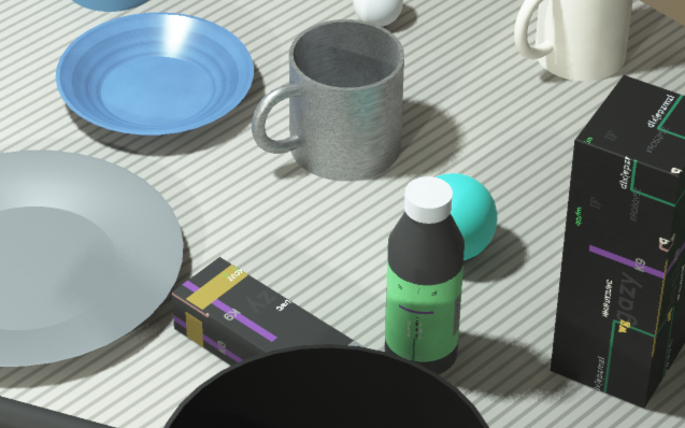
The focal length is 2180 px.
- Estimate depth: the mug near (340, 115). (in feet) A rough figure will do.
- 5 feet
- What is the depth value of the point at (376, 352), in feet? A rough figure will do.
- 4 feet
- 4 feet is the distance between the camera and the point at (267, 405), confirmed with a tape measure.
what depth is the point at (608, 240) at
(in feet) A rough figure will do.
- 4 feet
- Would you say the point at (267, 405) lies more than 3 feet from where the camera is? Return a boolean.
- true
